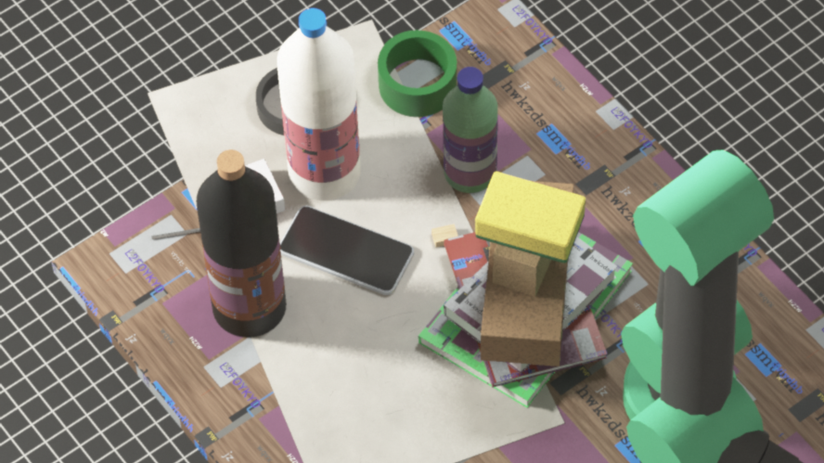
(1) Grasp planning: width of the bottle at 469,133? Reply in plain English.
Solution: The width across the bottle at 469,133 works out to 6 centimetres.
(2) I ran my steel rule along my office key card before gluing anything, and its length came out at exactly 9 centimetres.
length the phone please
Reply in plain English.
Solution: The overall length of the phone works out to 15 centimetres.
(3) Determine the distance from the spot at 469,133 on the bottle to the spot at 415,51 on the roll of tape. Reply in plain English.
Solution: As the crow flies, the spot at 469,133 on the bottle to the spot at 415,51 on the roll of tape is 24 centimetres.
